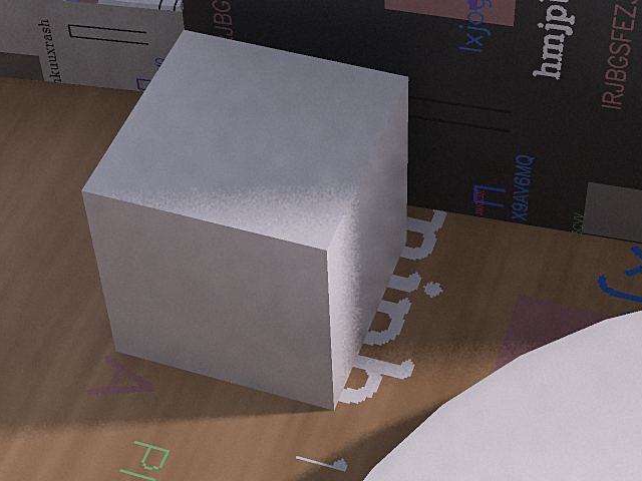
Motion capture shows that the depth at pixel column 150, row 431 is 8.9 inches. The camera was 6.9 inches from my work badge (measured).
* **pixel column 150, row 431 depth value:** 8.9 inches
